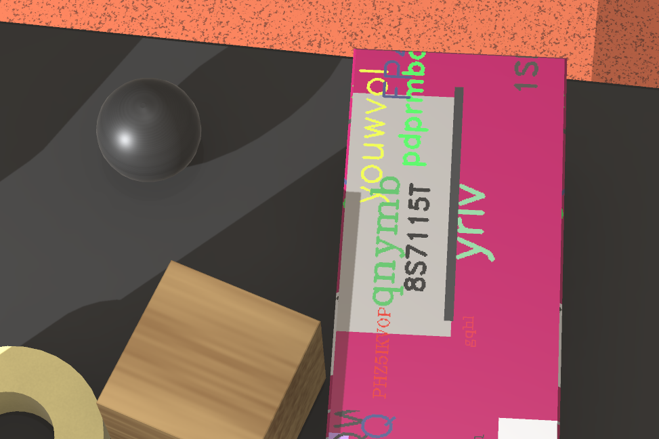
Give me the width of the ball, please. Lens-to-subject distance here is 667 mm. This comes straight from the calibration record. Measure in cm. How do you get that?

Depth ≈ 66.7 cm (your figure)
Edge pixels: (98, 139), (199, 120)
Size in pixels = sqrt((199 - 98)^2 + (139 - 120)^2) = 103 px
Focal length ≈ 1990 px
Physical size = depth * size in pixels / focal length = 66.7 * 103 / 1990 = 3.5 cm
